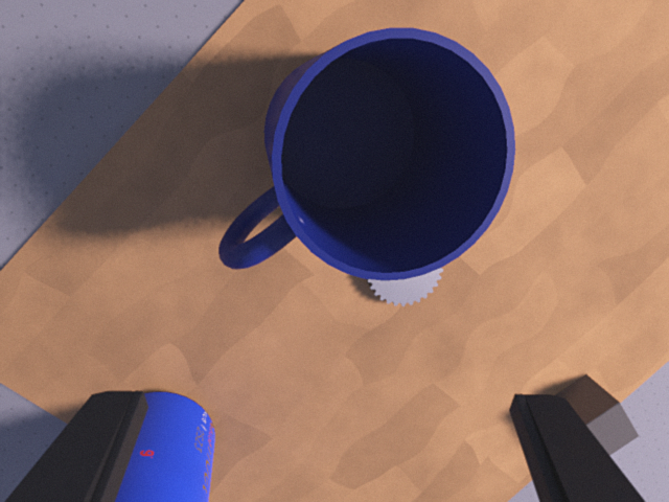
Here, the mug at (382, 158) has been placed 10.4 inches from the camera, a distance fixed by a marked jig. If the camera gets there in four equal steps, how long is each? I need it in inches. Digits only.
2.6
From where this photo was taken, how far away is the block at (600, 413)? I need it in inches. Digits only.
12
